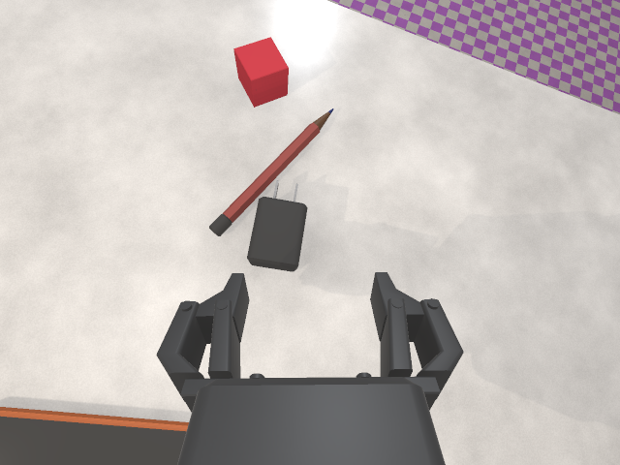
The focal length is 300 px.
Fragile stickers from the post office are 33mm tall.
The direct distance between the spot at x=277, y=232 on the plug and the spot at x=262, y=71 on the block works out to 108mm.
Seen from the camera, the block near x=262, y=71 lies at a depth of 194mm.
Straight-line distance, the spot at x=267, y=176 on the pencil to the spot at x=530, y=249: 193mm.
